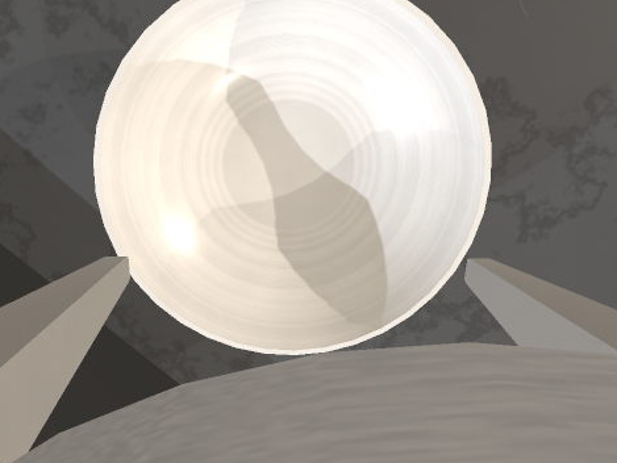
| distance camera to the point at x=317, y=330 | 0.228 m. |
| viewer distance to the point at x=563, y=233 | 0.264 m. |
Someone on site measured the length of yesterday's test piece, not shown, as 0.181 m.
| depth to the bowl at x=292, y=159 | 0.231 m. |
